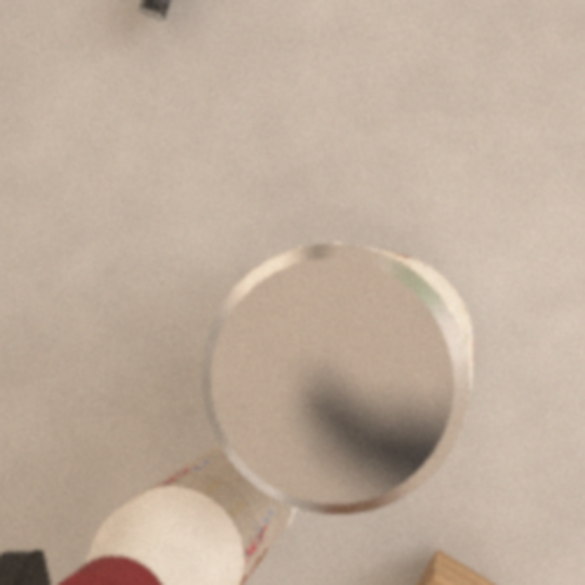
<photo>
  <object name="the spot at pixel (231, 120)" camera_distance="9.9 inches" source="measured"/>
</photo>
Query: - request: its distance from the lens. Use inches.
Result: 9.9 inches.
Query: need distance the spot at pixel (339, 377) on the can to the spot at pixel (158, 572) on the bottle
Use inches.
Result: It comes to 2.1 inches.
